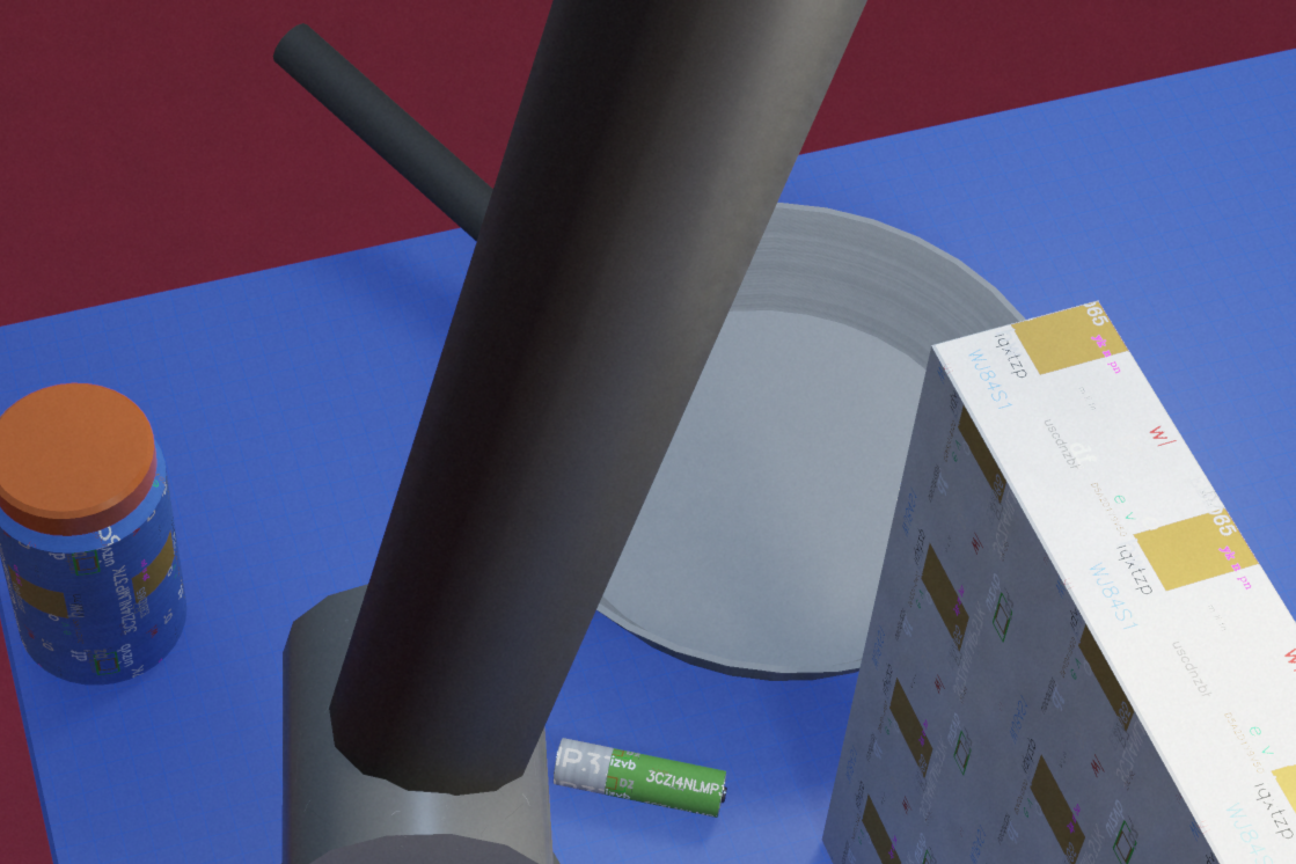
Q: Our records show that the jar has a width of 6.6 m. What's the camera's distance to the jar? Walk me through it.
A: 6.6 m can't be right, so I'll go by the picture.
True size ≈ 6.6 cm
Edges: (0, 555), (171, 512)
Size in pixels = √((171 - 0)² + (555 - 512)²) = 176 px
Focal length ≈ 2680 px
Depth = focal length × true size / size in pixels = 2680 × 6.6 / 176 = 100.5 cm
